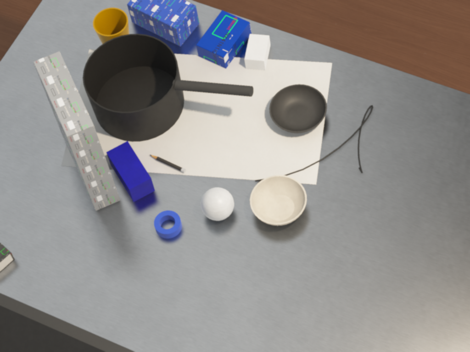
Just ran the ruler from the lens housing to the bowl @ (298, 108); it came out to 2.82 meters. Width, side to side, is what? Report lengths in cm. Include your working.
Distance = 282.0 cm (from the question)
Endpoints: (269, 108), (326, 108)
Apparent size = 326 - 269 = 57 px
Focal length ≈ 1350 px
Actual size = distance * apparent size / focal length = 282.0 * 57 / 1350 = 11.9 cm
